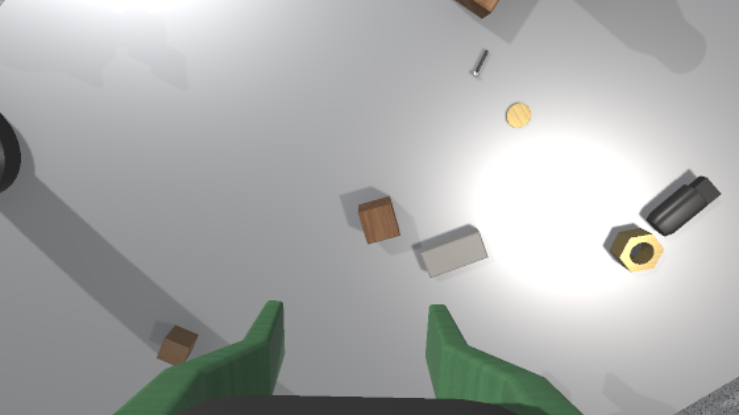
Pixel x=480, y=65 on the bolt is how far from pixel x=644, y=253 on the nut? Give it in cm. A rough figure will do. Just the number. 22
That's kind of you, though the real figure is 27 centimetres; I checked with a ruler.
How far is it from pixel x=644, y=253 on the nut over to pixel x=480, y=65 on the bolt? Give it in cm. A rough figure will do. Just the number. 27
